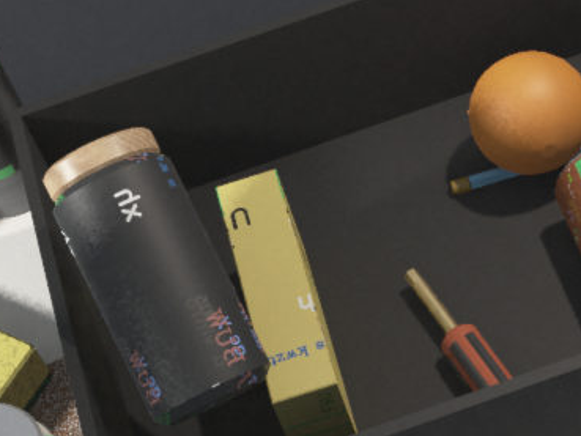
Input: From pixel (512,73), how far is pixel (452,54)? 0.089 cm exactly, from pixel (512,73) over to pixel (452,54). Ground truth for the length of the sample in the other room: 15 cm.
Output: Roughly 8.1 cm. The 0.089 cm figure must have the wrong number or unit.
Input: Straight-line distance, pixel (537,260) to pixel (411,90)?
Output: 14.9 cm
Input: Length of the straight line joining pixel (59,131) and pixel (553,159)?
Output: 30.2 cm
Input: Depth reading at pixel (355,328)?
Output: 107.5 cm
